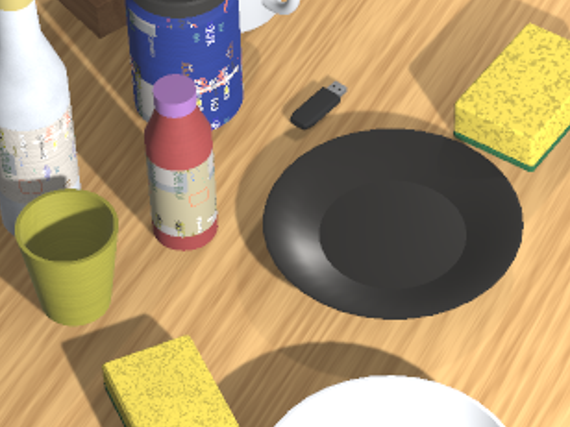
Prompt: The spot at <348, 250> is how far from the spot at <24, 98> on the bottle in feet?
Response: 0.9 ft

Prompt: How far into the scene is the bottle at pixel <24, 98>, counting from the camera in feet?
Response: 5.7 ft

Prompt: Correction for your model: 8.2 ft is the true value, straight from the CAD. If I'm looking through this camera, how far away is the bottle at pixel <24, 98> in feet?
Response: 8.2 ft

